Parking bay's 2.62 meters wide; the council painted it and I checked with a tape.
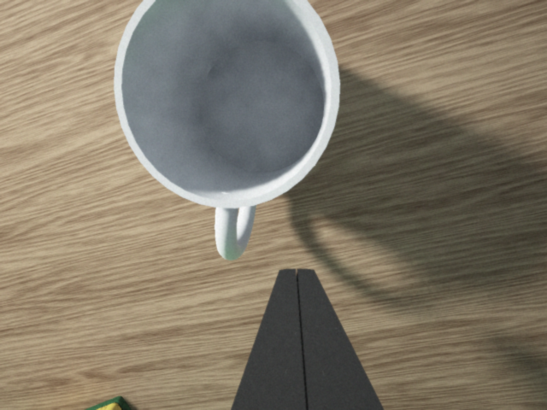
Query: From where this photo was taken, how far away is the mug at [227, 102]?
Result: 0.19 meters.
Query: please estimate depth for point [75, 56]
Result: 0.2 meters.
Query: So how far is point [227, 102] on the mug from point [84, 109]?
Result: 0.1 meters.
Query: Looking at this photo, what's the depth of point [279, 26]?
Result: 0.14 meters.
